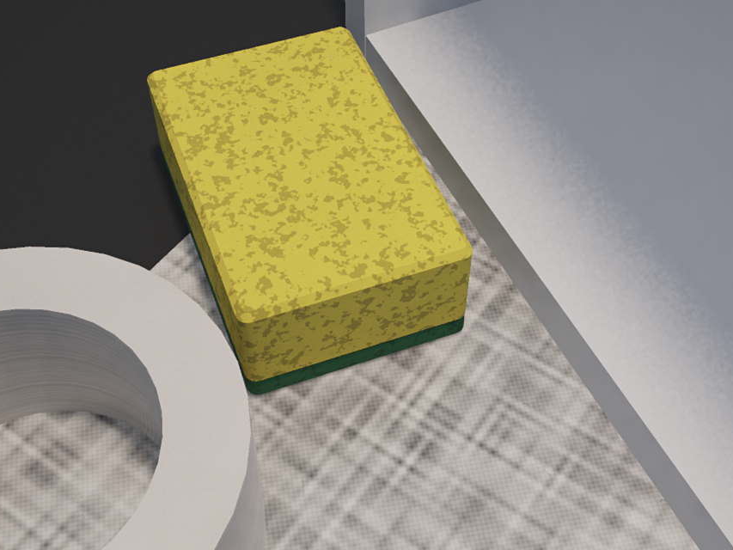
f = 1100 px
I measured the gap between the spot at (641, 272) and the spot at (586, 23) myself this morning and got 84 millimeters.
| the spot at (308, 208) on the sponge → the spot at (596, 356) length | 66 millimeters. |
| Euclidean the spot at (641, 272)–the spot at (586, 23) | 84 millimeters. |
